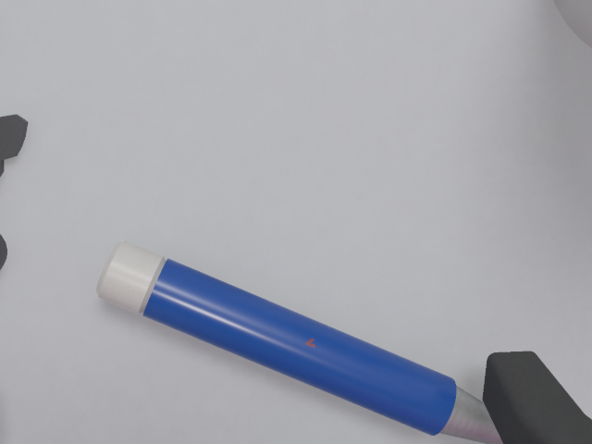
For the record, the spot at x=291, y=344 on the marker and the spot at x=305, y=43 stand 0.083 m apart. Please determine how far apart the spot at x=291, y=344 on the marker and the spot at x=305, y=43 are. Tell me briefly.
0.083 m

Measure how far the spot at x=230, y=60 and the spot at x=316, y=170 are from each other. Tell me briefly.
It comes to 0.039 m.

